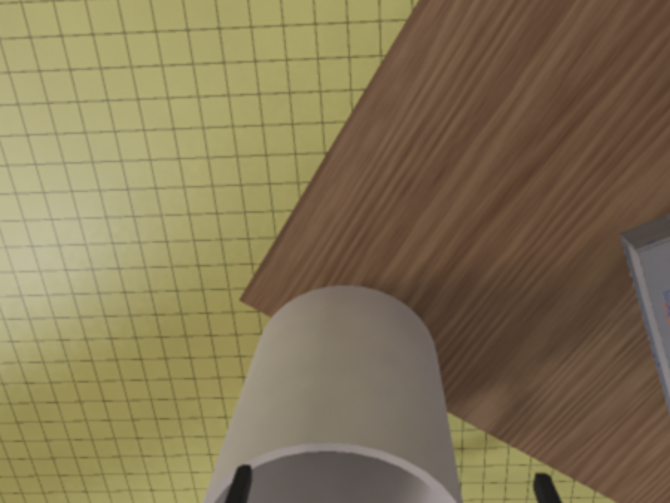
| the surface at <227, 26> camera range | 23 cm |
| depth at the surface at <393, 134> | 24 cm |
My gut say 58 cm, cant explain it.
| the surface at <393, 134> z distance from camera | 24 cm |
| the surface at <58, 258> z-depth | 28 cm |
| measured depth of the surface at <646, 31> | 22 cm |
